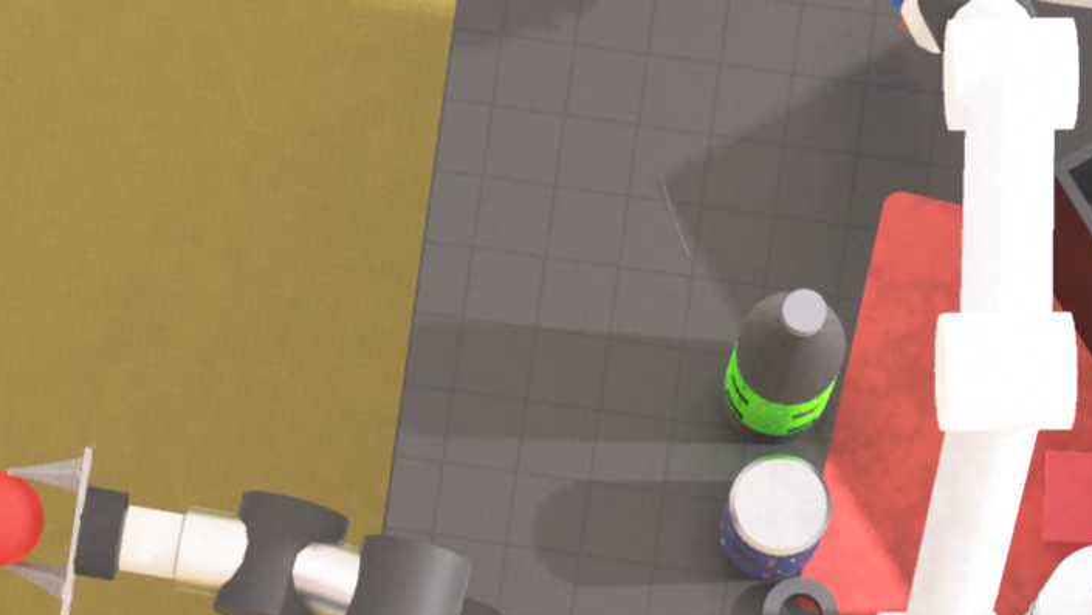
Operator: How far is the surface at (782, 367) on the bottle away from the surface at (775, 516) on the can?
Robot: Around 0.4 feet.
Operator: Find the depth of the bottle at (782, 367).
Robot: Around 14.8 feet.
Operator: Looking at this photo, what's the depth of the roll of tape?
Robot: Around 15.4 feet.
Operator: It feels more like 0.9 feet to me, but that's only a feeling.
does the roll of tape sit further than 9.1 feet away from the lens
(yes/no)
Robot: Yes.
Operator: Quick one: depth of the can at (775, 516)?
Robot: Around 15.1 feet.
